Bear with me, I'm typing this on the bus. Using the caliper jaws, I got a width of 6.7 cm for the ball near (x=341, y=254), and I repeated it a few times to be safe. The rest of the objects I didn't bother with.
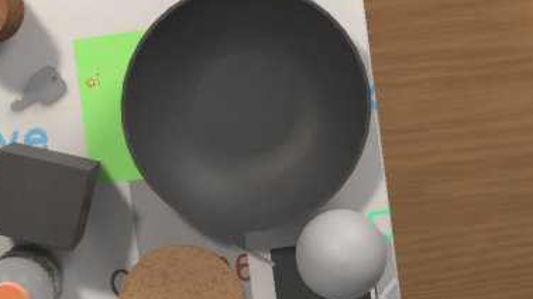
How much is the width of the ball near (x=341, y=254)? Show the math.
Actual size = 6.7 cm (given)
Answer: 6.7 cm
